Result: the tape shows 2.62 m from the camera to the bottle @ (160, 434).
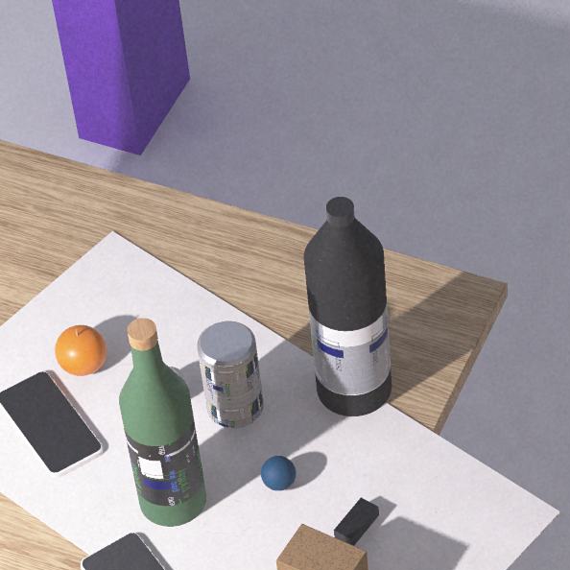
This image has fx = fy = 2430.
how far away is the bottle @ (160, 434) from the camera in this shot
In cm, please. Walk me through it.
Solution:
Depth ≈ 262.0 cm (as stated)
No estimate is needed, so the answer is 262.0 cm.
